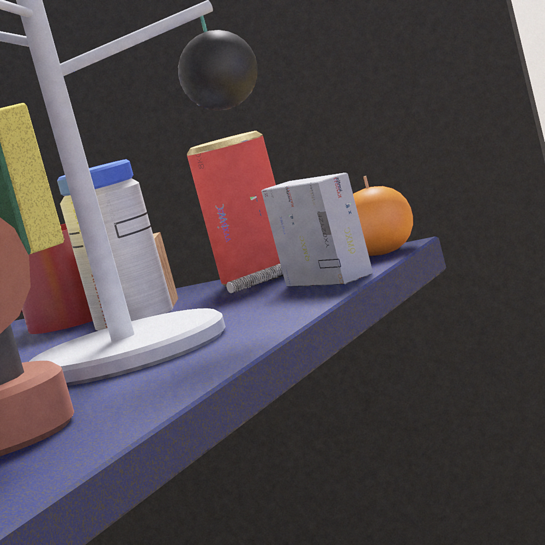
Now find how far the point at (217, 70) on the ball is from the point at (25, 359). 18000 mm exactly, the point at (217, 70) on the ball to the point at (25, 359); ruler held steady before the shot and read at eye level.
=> That 18000 mm doesn't fit this picture. I'd estimate 290 mm.
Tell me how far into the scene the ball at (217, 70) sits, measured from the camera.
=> 1054 mm
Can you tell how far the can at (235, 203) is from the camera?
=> 1253 mm
